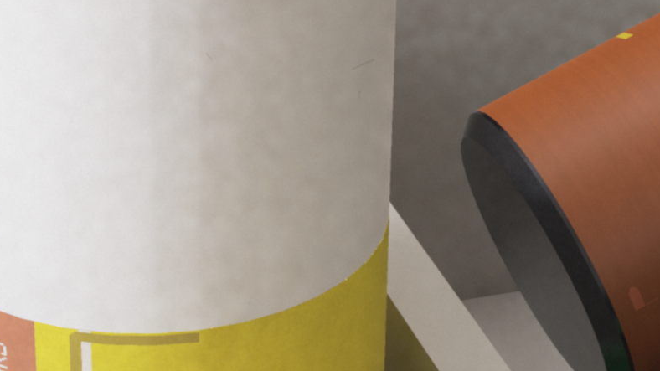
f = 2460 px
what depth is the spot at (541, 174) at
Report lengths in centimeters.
52.9 cm
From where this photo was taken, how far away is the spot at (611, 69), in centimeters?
54.4 cm
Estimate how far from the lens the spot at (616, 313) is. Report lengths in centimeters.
52.7 cm
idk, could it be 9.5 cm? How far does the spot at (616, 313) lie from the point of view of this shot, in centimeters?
52.7 cm
